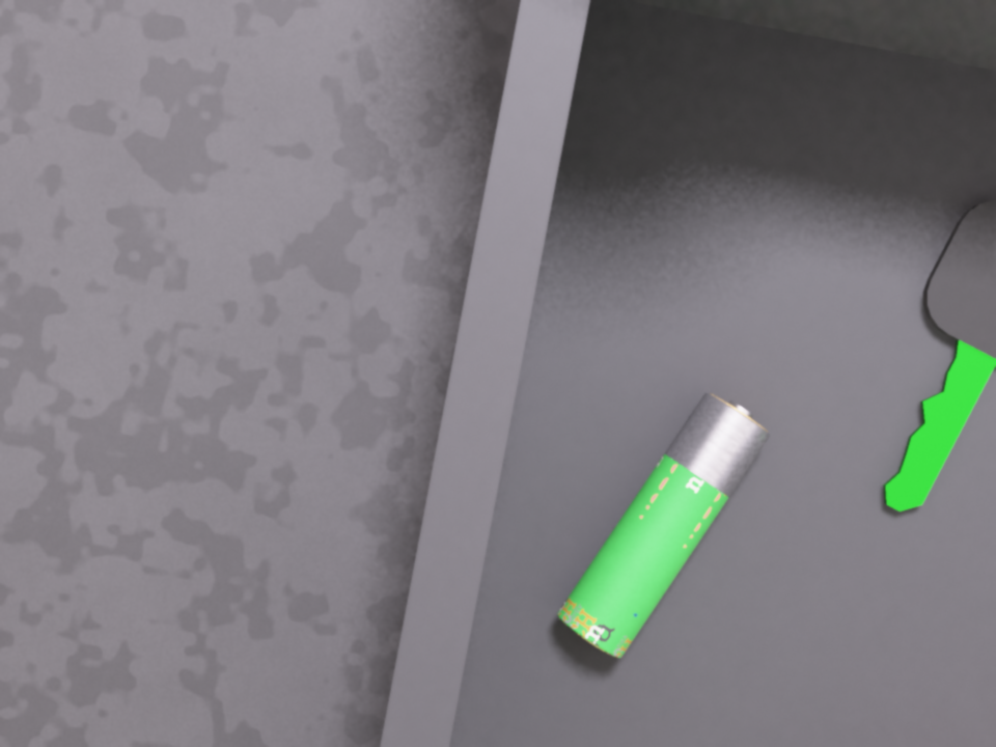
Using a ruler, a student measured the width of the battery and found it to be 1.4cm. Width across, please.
1.4cm
